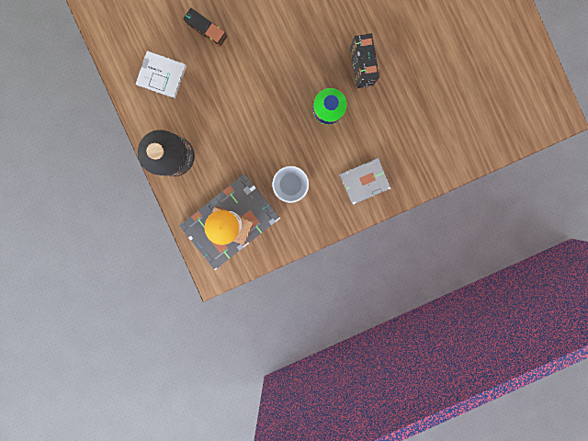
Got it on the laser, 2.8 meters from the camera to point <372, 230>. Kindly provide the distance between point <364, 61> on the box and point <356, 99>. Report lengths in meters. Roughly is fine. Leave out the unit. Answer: 0.2
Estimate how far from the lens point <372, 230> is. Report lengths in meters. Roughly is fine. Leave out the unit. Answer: 2.8
